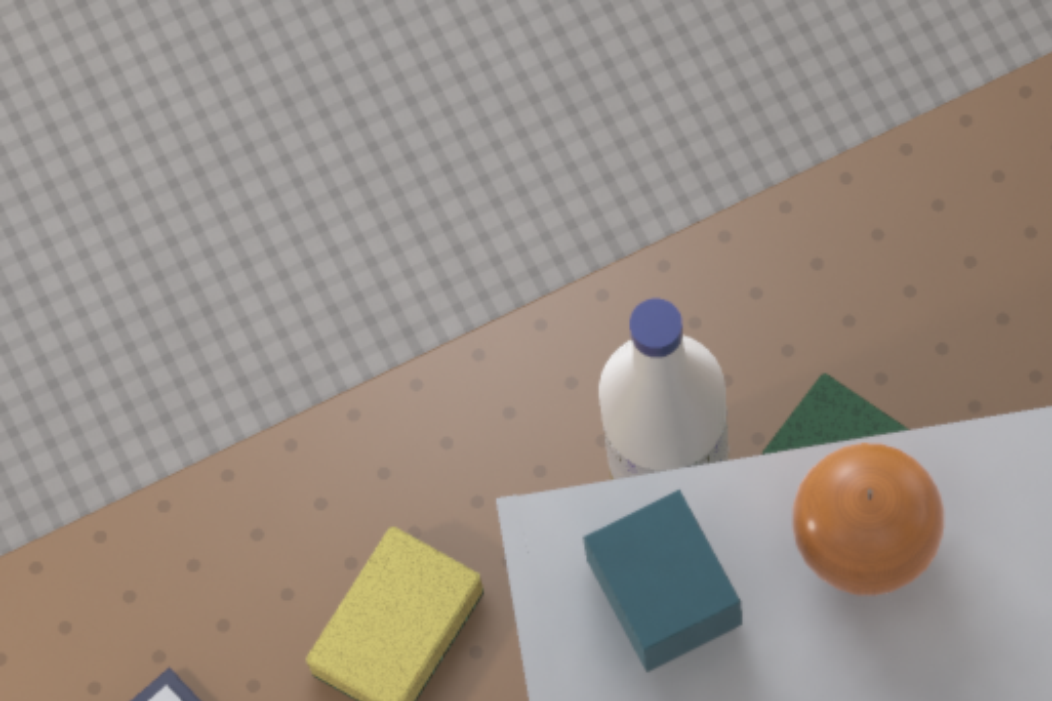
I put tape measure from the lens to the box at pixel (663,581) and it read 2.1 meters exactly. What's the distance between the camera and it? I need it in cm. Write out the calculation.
Depth ~ 210.0 cm (given)
Answer: 210.0 cm
